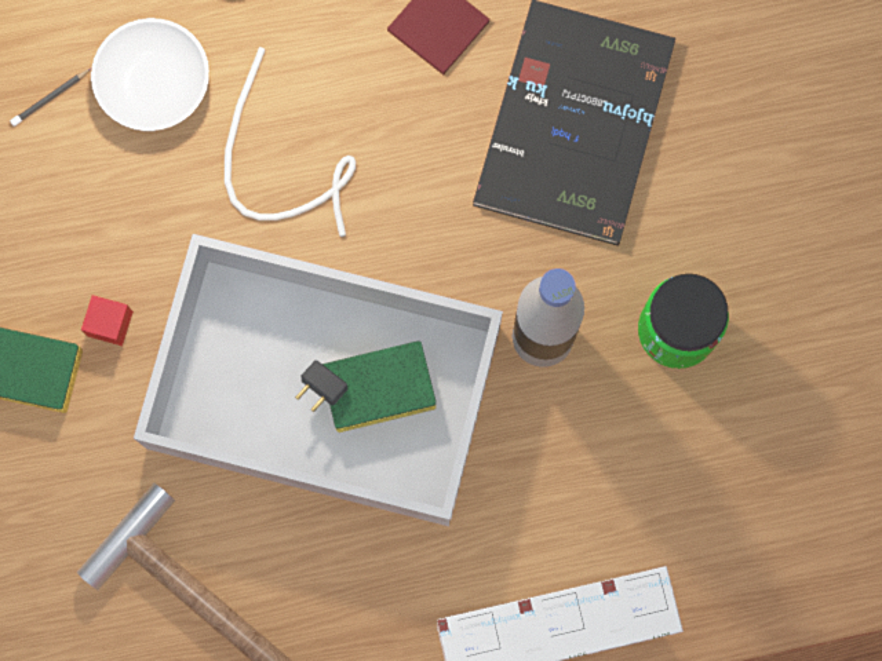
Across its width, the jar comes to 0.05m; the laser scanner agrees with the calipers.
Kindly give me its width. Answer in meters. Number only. 0.05
